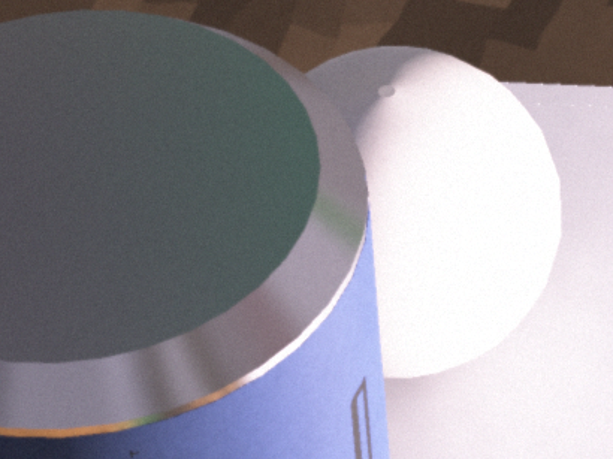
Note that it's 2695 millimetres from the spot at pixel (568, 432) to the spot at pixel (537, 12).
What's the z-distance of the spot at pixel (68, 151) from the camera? about 443 millimetres
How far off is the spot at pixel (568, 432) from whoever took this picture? about 638 millimetres
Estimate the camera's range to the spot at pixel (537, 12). about 3319 millimetres
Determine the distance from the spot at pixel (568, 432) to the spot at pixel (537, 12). 2695 millimetres
